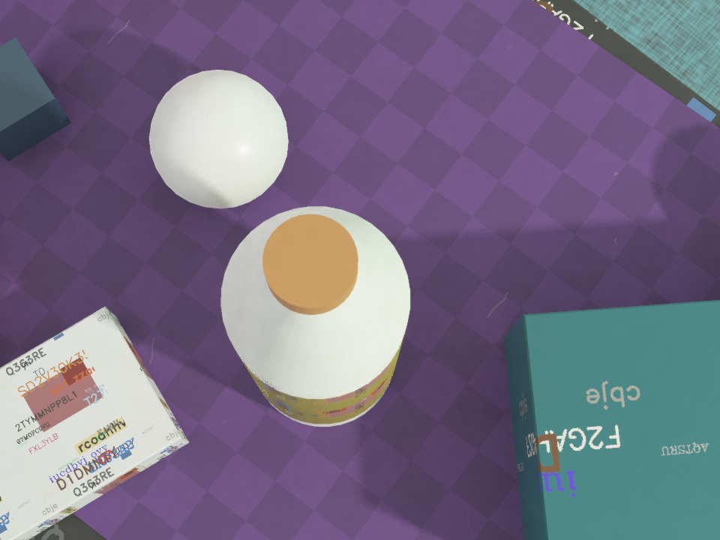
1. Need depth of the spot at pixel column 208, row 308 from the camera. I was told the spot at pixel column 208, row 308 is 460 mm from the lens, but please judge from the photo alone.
Maybe 608 mm.
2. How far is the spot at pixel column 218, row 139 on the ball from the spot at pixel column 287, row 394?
Around 140 mm.
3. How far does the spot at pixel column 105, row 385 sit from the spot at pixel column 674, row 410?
About 250 mm.
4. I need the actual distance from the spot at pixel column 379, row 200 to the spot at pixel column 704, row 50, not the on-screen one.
Close to 825 mm.
